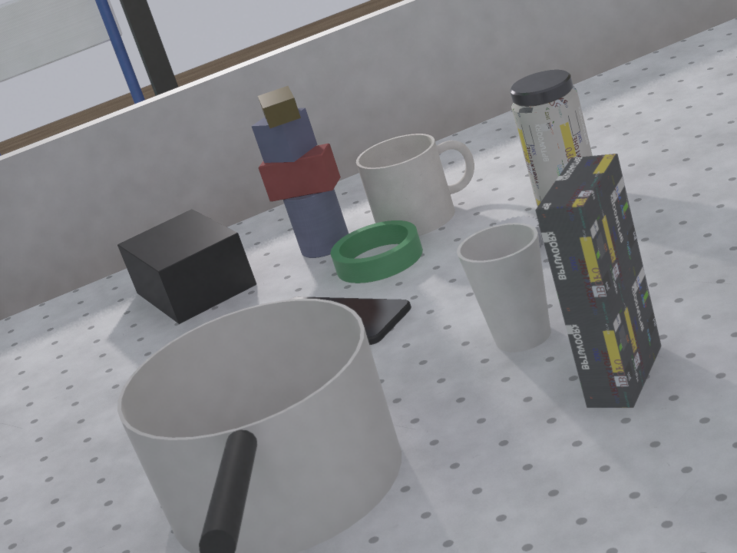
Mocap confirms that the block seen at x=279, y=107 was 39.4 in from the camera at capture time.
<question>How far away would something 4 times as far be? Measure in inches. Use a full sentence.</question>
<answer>It works out to 157.6 in.</answer>
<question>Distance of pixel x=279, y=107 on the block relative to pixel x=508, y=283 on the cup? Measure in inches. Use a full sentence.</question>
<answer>The Euclidean distance from pixel x=508, y=283 on the cup to pixel x=279, y=107 on the block measures 11.2 in.</answer>
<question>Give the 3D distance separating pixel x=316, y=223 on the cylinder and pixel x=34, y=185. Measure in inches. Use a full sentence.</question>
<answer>In the real scene, pixel x=316, y=223 on the cylinder and pixel x=34, y=185 are separated by 11.3 in, point to point.</answer>
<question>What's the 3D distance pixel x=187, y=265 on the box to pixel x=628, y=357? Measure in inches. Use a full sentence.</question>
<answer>Taking depth into account, pixel x=187, y=265 on the box and pixel x=628, y=357 are 15.7 in apart.</answer>
